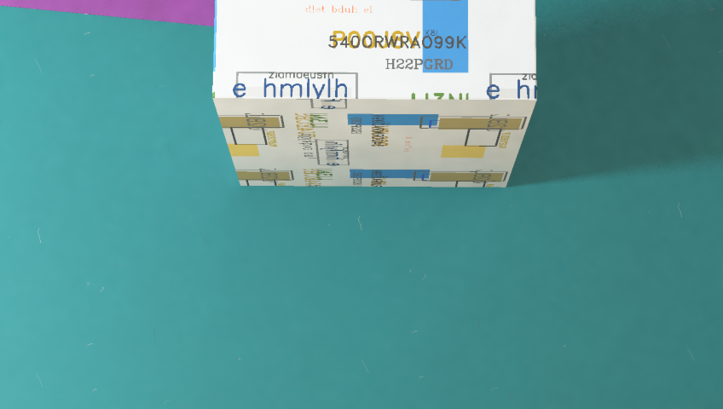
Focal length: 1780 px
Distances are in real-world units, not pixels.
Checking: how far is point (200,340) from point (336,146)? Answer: 17.5 cm
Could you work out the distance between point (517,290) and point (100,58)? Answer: 31.6 cm
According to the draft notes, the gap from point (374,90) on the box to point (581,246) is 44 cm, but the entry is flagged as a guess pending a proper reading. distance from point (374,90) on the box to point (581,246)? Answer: 26.1 cm
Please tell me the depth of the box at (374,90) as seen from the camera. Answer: 95.3 cm
